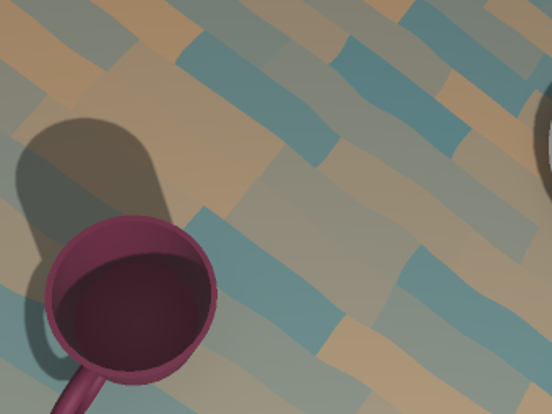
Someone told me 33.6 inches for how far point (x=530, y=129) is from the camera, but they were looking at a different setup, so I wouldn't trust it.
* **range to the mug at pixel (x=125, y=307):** 14.7 inches.
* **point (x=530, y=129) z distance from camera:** 19.1 inches.
